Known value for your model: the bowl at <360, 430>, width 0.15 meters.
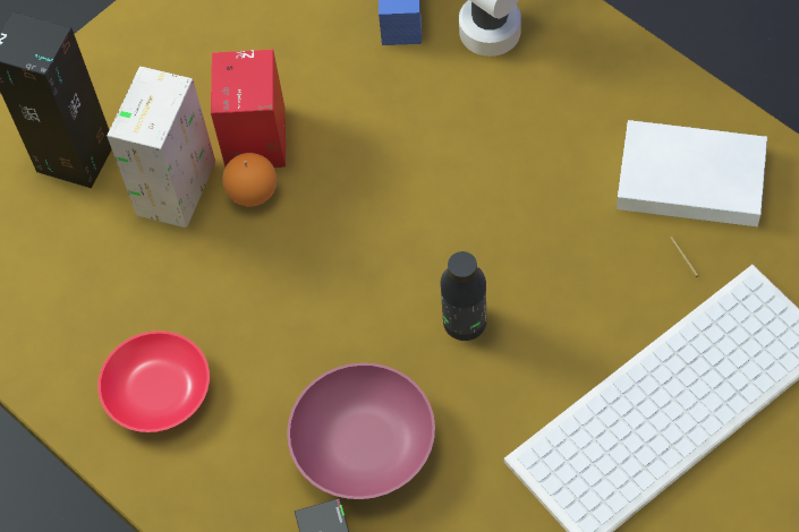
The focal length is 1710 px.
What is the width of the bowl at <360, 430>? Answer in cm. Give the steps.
True size = 15.0 cm (your figure)
There's nothing to calculate: the width is 15.0 cm.
